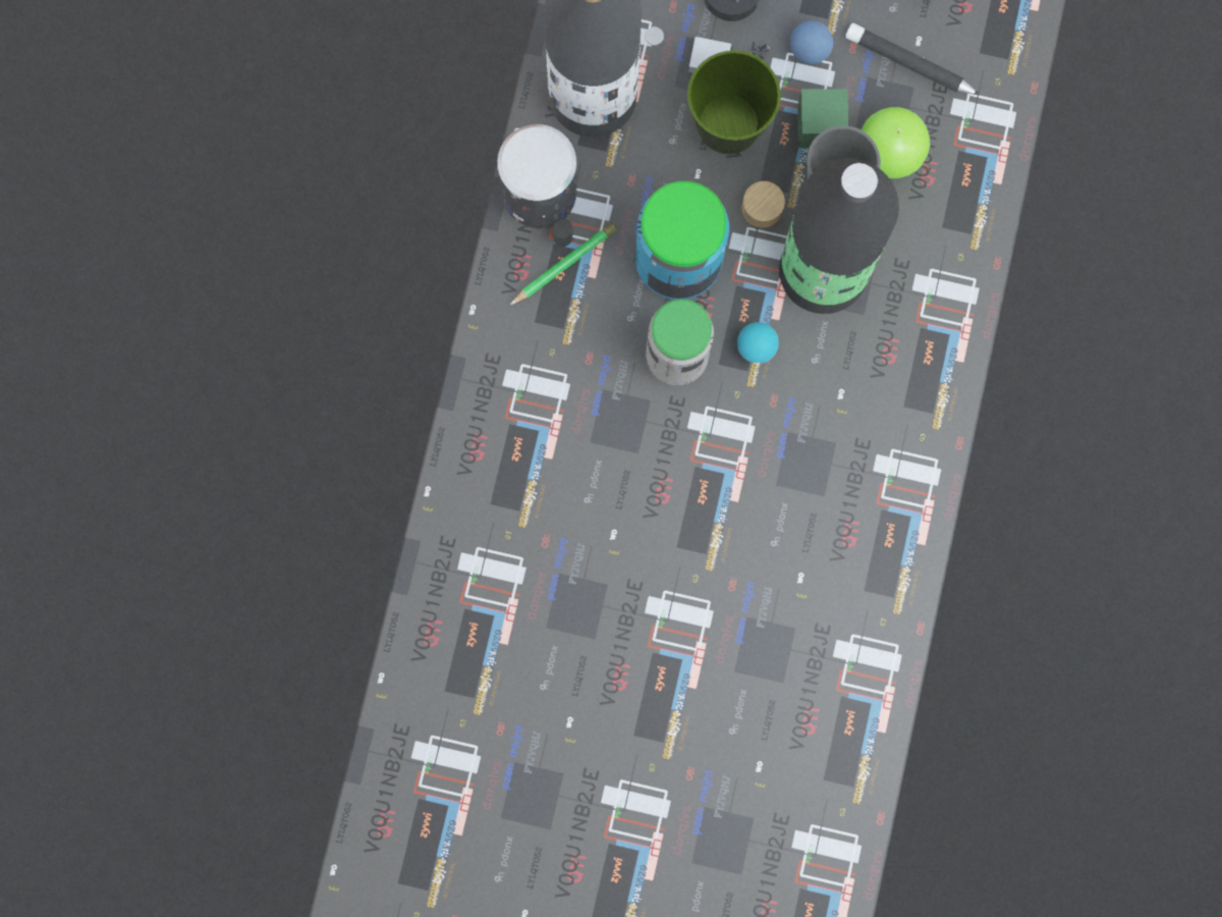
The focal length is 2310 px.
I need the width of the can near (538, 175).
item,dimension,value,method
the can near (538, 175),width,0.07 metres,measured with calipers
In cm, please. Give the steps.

Real span ≈ 7.0 cm (as stated)
Answer: 7.0 cm
